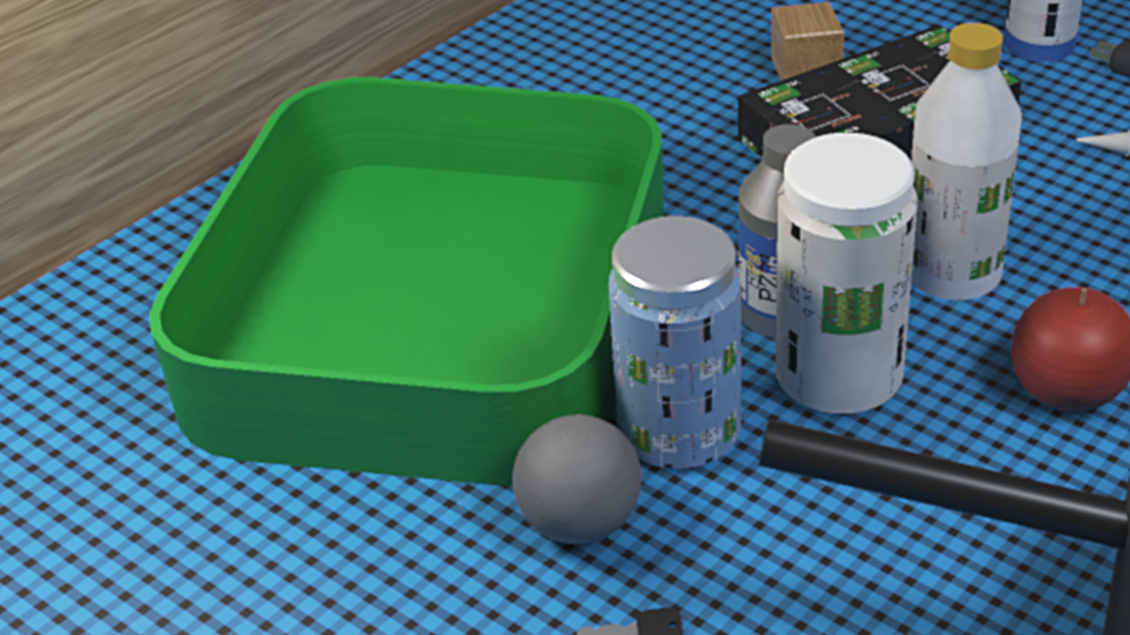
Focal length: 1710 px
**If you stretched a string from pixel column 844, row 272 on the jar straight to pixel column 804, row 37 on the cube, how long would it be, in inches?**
14.2 inches

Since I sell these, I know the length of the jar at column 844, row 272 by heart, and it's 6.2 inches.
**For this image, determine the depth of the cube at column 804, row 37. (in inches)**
47.9 inches

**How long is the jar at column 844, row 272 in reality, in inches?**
6.2 inches

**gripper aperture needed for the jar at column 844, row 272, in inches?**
2.8 inches

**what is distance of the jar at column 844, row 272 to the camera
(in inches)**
35.6 inches

